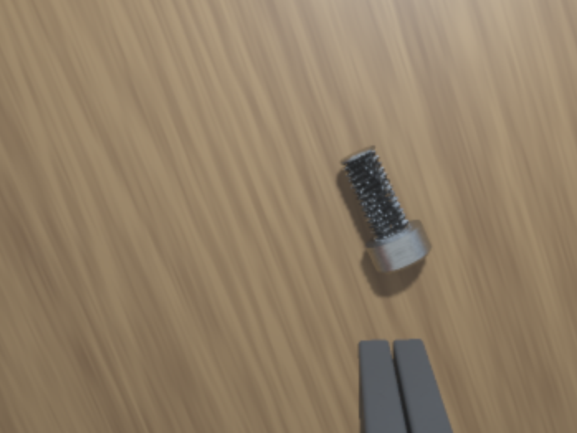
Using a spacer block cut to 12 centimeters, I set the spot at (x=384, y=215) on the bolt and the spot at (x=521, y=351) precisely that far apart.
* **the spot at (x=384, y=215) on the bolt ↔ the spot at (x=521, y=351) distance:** 12 centimeters
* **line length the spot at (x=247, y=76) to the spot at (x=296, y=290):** 12.1 centimeters
